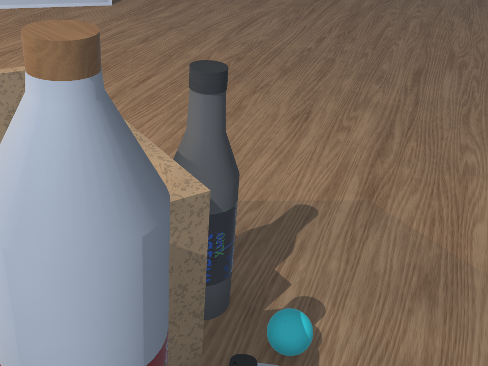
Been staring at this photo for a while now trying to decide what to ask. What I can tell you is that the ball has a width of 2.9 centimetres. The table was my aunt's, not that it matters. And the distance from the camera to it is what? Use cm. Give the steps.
True size = 2.9 cm (your figure)
Endpoints: (267, 332), (312, 332)
Size in the image = 312 - 267 = 45 px
Focal length ≈ 600 px
Distance = focal length · true size / size in the image = 600 · 2.9 / 45 = 38.7 cm
